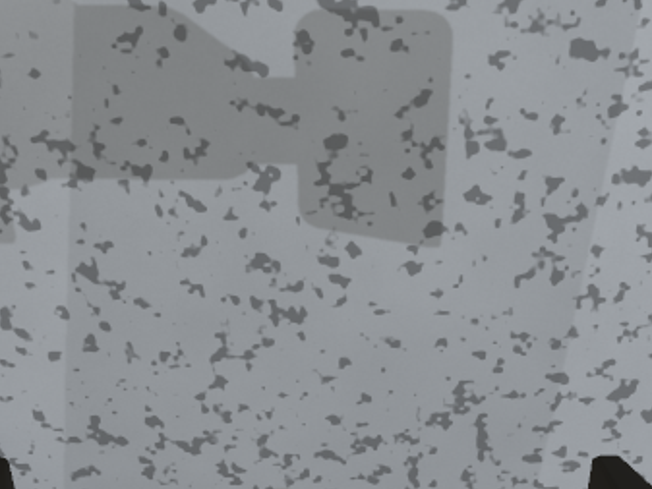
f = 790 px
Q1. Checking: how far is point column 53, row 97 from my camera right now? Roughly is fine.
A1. The depth of point column 53, row 97 is 18 cm.

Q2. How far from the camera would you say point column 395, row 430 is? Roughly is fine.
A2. The camera sees point column 395, row 430 at a depth of 22 cm.

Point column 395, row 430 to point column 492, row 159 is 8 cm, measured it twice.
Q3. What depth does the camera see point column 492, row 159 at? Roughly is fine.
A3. Point column 492, row 159 is at a depth of 17 cm.

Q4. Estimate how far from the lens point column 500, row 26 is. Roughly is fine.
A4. The depth of point column 500, row 26 is 16 cm.

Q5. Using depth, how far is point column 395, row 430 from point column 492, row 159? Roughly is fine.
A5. A string stretched from point column 395, row 430 to point column 492, row 159 would measure 8 cm.

